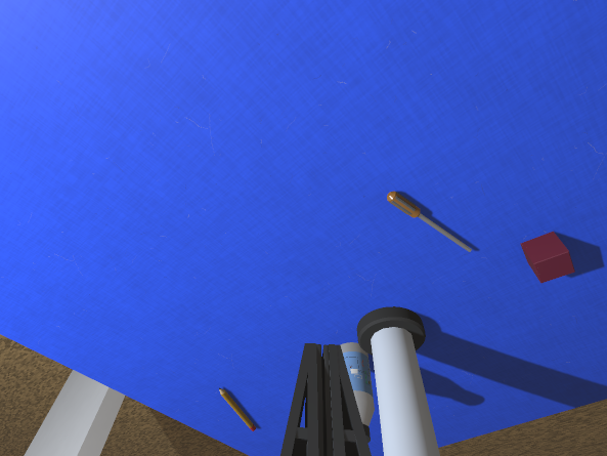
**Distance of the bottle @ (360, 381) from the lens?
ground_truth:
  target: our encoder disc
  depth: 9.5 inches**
Seen from the camera, the bottle @ (360, 381) lies at a depth of 19.9 inches.

